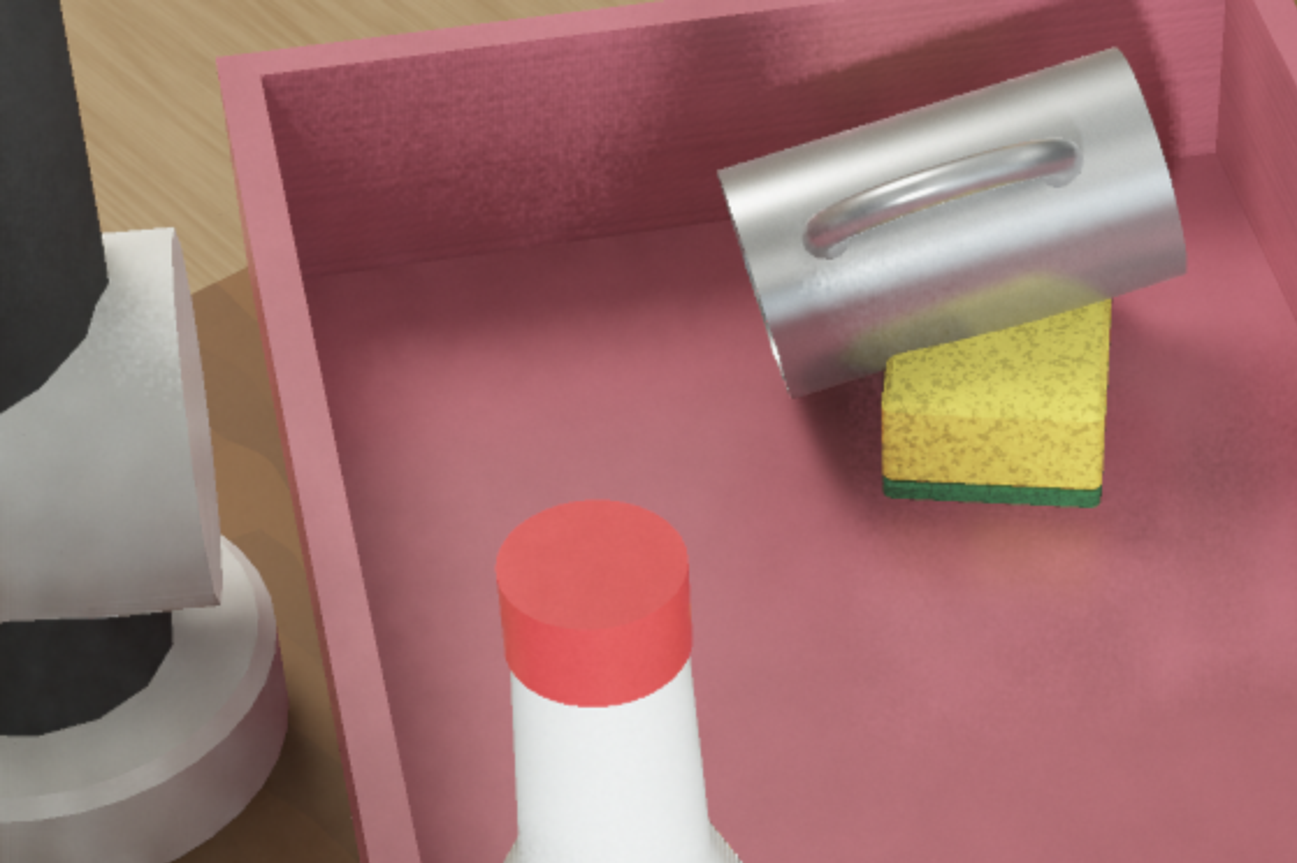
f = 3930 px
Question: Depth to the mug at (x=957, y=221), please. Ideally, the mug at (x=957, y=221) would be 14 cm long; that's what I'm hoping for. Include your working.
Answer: Actual size ~ 11.4 cm
Edges: (752, 286), (1161, 156)
Size in the image = sqrt((1161 - 752)**2 + (286 - 156)**2) = 429 px
Distance from the camera = focal length * actual size / size in the image = 3930 * 11.4 / 429 = 104.4 cm
